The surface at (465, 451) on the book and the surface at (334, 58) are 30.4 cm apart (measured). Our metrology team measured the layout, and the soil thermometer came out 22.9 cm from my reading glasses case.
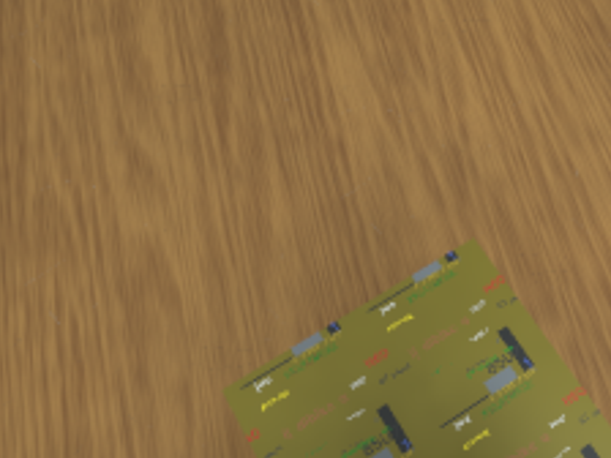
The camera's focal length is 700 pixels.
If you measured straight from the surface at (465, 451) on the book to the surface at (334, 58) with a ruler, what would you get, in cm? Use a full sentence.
A straight line from the surface at (465, 451) on the book to the surface at (334, 58) would be 30.4 centimetres long.
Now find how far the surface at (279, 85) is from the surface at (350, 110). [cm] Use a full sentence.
The segment joining the surface at (350, 110) and the surface at (279, 85) has a length of 5.6 centimetres.
